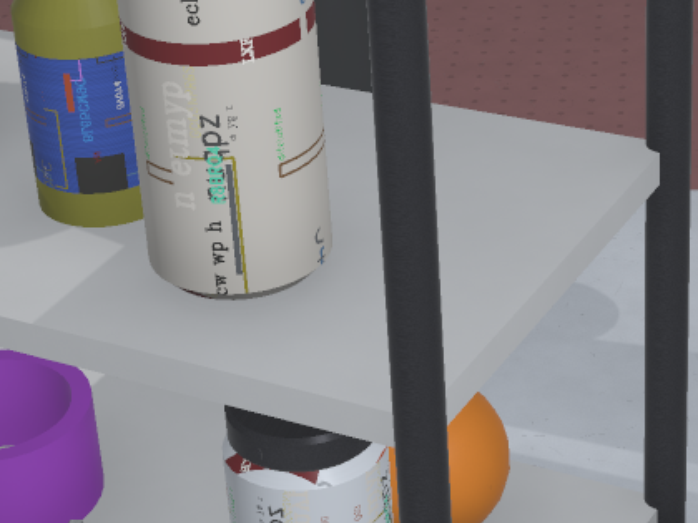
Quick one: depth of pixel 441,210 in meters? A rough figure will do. 0.91 m
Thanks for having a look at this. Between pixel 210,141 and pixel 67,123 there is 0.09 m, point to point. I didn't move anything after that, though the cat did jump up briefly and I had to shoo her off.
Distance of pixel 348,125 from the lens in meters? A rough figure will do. 0.92 m
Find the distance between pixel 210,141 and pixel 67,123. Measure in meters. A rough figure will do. 0.09 m
